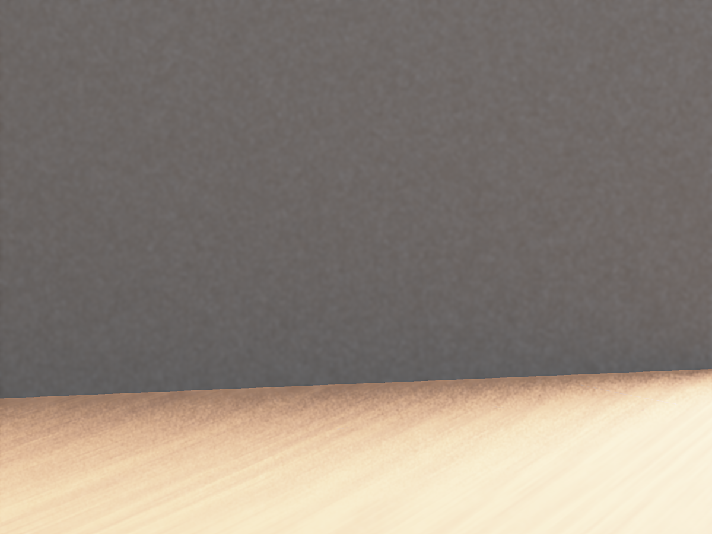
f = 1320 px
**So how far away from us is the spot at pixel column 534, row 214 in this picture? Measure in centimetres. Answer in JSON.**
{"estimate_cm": 39.2}

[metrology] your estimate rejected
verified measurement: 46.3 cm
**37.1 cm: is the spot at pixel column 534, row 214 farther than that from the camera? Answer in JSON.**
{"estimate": true}

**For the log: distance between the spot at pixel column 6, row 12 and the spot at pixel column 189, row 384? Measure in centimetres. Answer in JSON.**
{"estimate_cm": 13.5}

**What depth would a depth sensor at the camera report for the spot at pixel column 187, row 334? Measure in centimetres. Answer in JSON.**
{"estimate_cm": 44.3}

